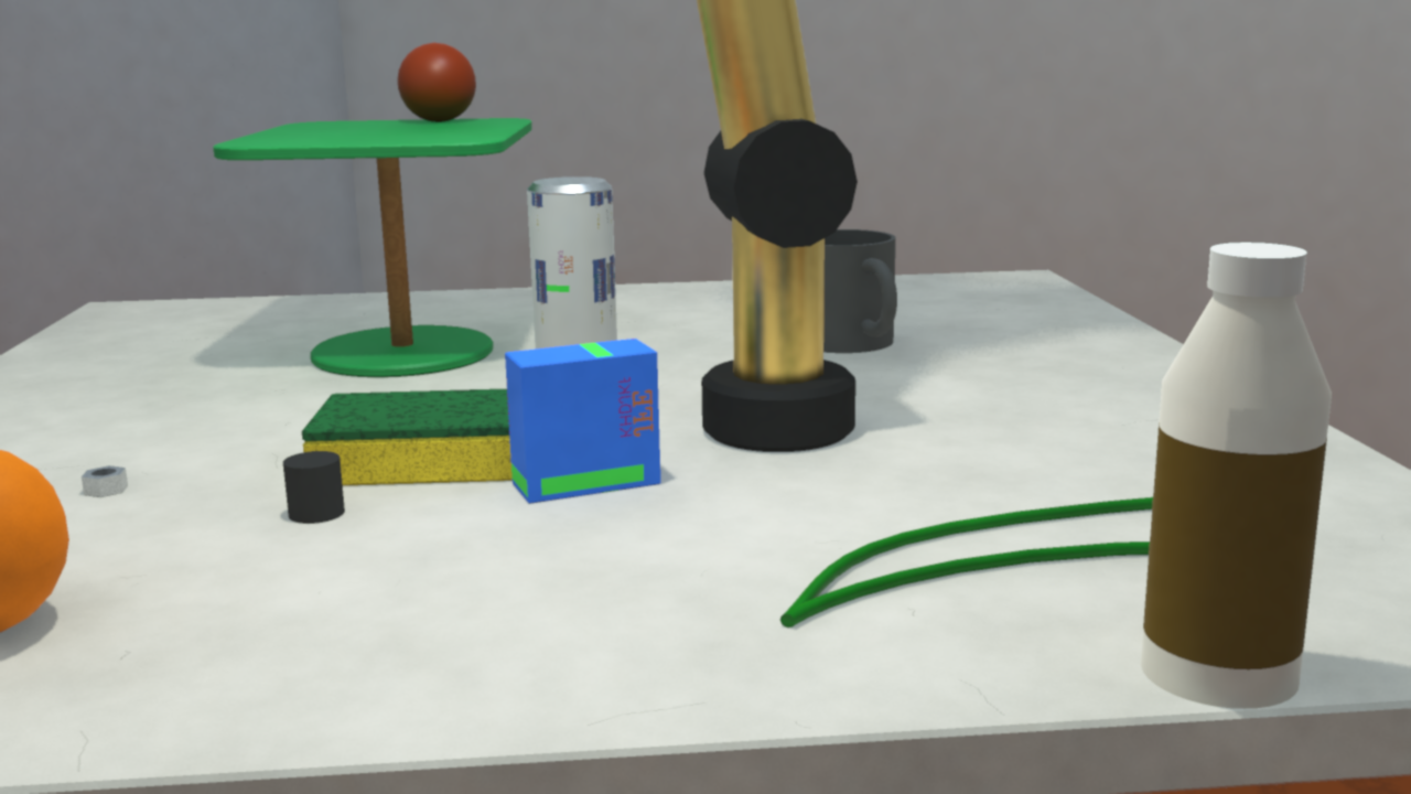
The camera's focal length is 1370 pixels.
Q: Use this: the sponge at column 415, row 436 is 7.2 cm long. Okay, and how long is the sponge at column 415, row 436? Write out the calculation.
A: True size ≈ 7.2 cm (as stated)
So the length is 7.2 cm.
